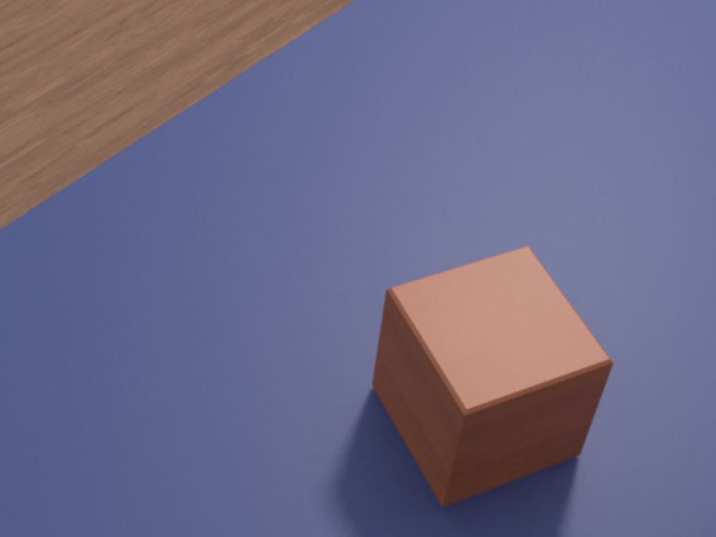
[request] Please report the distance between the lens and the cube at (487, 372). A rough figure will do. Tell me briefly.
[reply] The camera sees the cube at (487, 372) at a depth of 15 in.
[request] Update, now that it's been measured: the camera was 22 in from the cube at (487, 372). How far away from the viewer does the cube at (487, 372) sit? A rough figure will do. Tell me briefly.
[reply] The cube at (487, 372) has a depth from the camera of 22 in.
